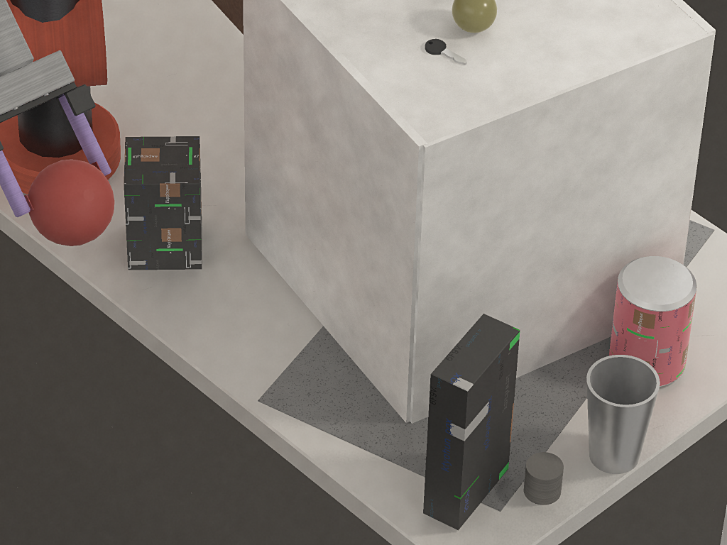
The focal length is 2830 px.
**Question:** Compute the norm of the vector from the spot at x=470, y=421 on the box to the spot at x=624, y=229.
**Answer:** 0.3 metres

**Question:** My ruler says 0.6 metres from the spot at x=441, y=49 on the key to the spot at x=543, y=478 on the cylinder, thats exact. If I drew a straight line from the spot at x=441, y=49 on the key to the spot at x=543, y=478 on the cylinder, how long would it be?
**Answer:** 0.6 metres

